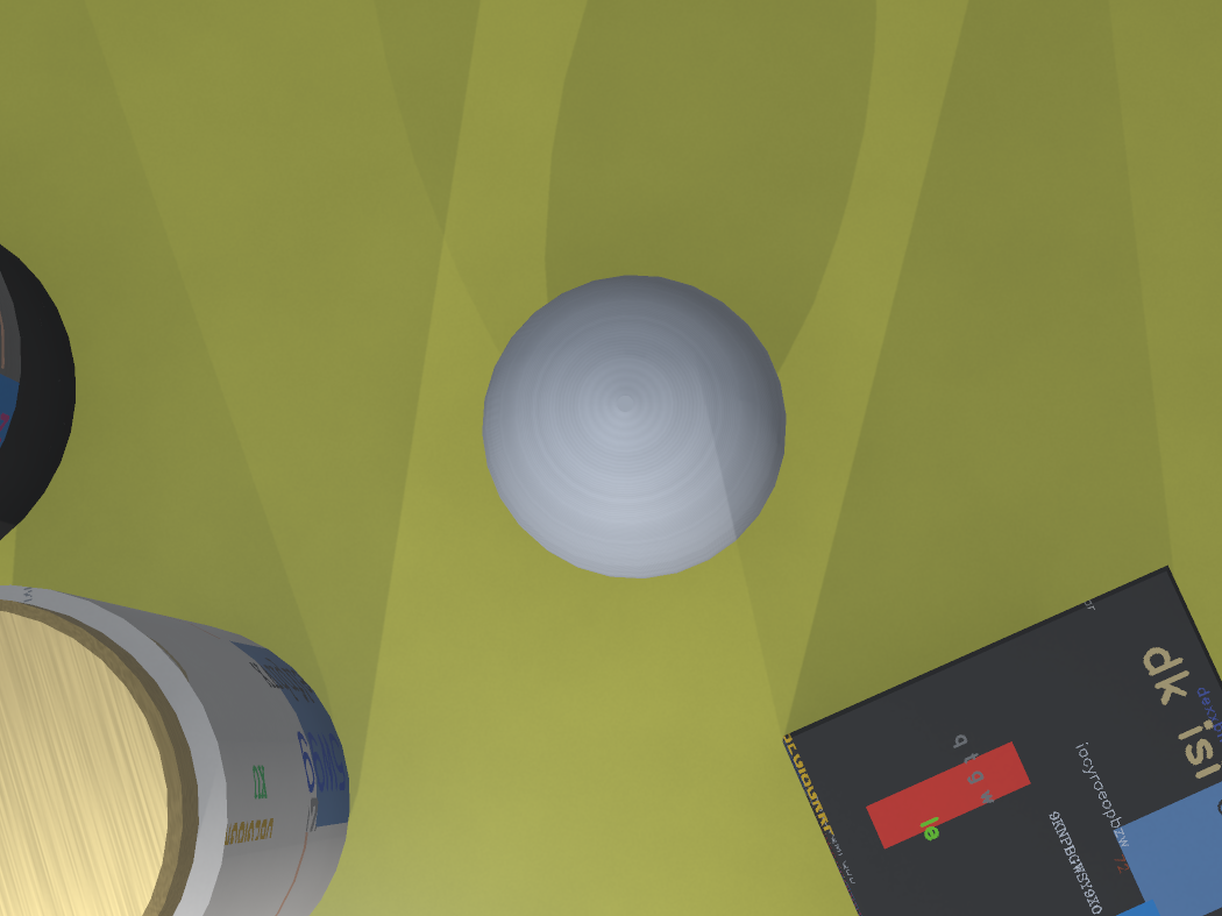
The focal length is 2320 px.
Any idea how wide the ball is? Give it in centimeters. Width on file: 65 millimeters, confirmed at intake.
6.5 cm
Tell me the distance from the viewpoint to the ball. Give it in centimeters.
48 cm
